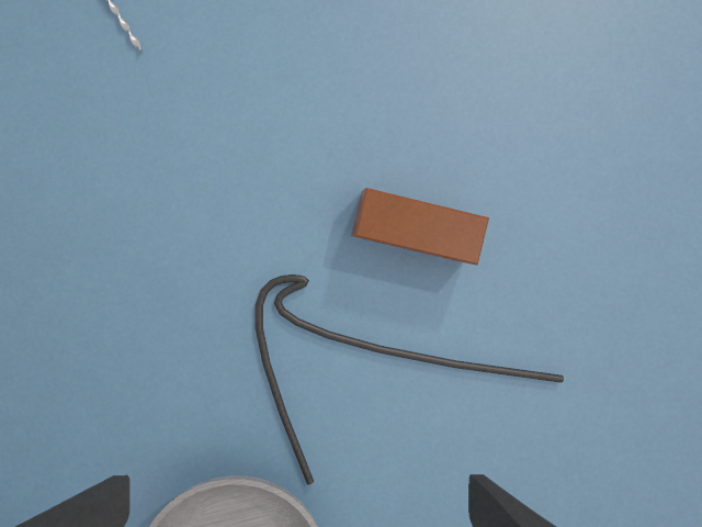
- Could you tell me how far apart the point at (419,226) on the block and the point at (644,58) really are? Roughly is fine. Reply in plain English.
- About 17cm.
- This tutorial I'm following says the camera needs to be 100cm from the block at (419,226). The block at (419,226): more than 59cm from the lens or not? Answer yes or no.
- No.
